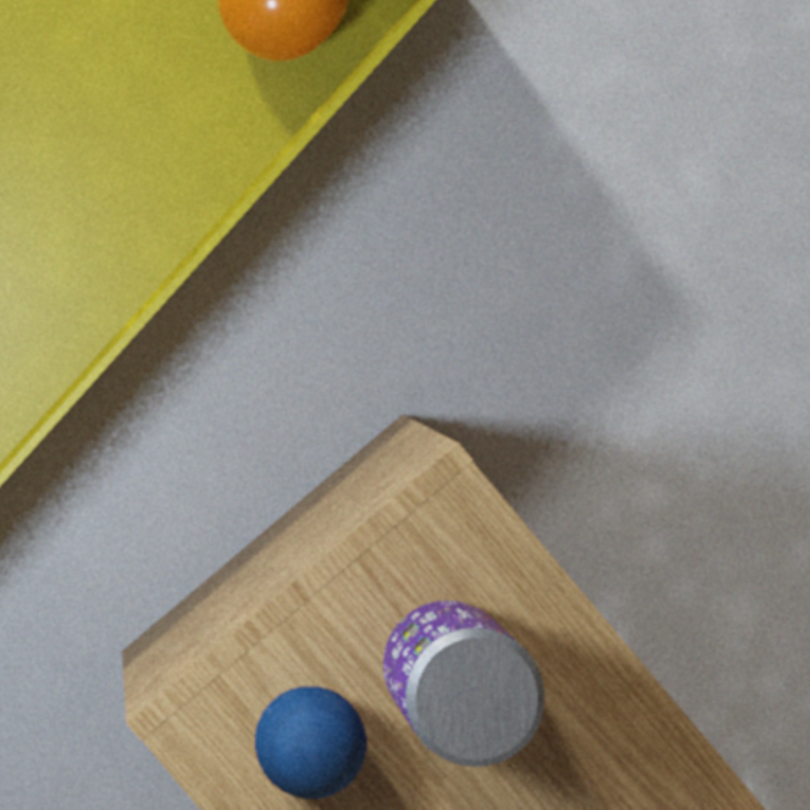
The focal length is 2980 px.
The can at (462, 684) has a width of 0.06m.
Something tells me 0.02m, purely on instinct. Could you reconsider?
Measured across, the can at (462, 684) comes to 0.06m.
